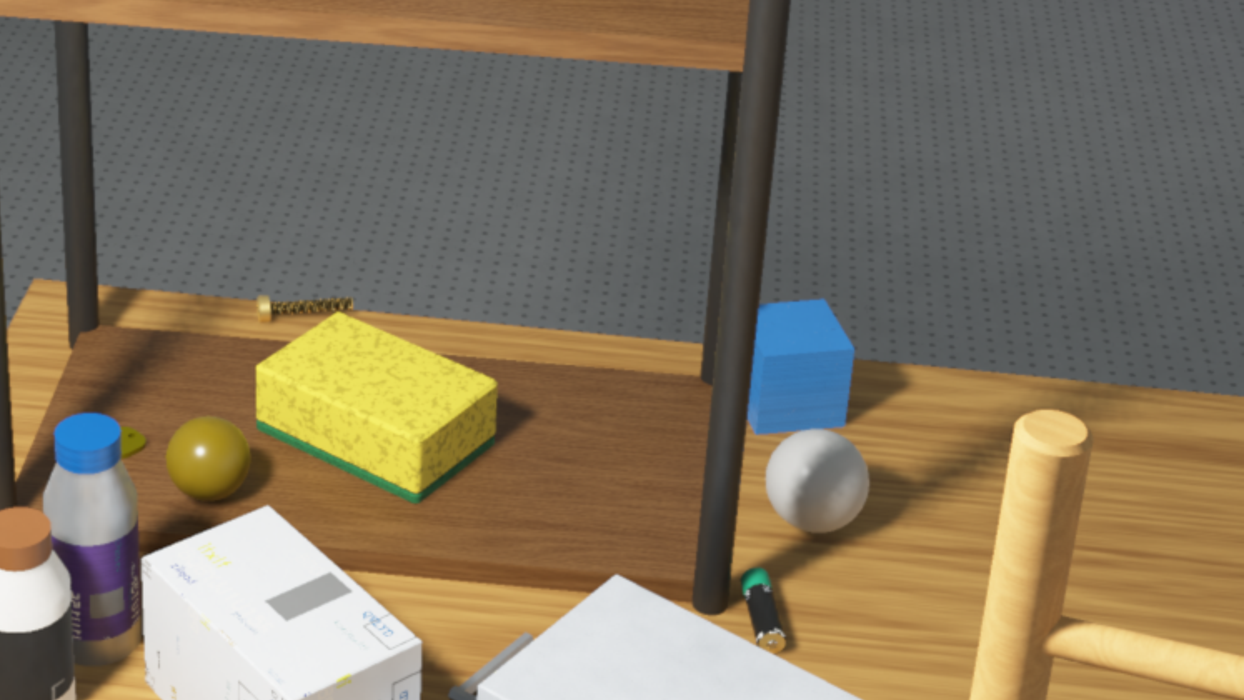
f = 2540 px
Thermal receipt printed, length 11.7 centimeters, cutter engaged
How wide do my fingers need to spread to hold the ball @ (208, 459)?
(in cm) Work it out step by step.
Depth: about 127.9 cm
Opposite edges: (167, 459), (248, 459)
Size in the image = 248 - 167 = 81 px
Real size = depth * size in the image / focal length = 127.9 * 81 / 2540 = 4.1 cm
